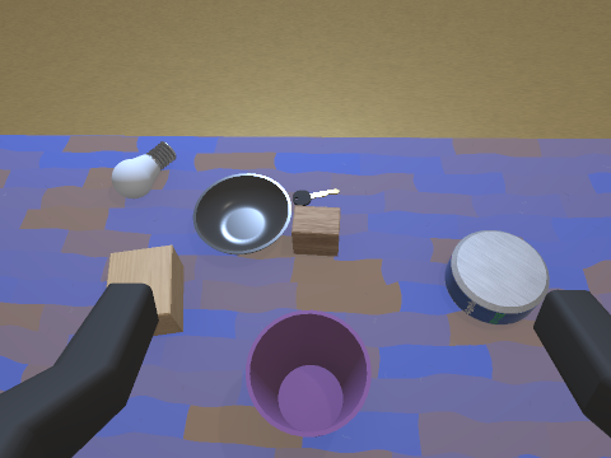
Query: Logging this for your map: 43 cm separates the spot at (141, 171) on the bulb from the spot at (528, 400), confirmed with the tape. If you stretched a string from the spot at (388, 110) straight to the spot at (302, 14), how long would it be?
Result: Approximately 71.2 cm
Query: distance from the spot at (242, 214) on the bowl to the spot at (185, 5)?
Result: Approximately 197.1 cm
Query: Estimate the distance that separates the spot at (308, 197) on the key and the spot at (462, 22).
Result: Approximately 181.3 cm
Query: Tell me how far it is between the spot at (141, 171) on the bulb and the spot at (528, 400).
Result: 43 cm
